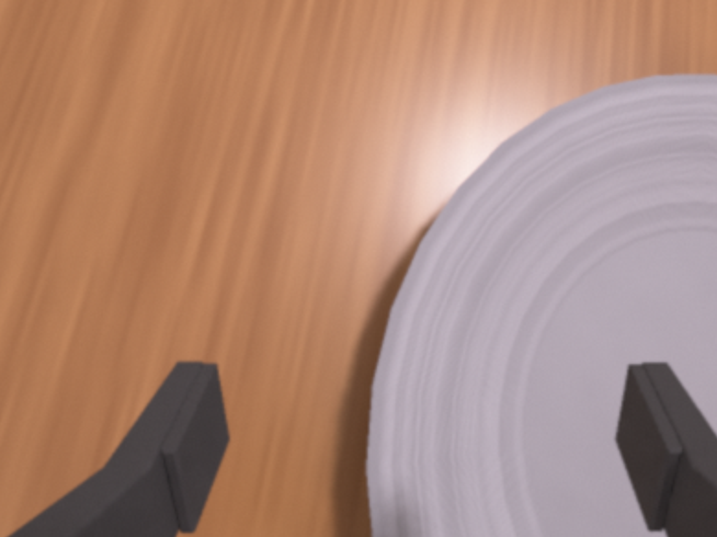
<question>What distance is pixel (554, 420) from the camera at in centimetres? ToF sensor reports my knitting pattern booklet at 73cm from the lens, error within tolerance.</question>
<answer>20.1 centimetres</answer>
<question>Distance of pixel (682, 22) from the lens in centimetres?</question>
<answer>23.6 centimetres</answer>
